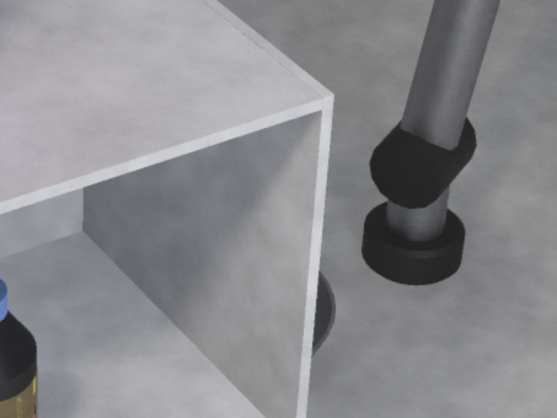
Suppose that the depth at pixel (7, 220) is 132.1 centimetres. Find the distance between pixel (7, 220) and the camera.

132.1 centimetres

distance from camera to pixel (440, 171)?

Approx. 166.5 centimetres

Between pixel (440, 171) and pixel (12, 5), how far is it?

Approx. 60.4 centimetres

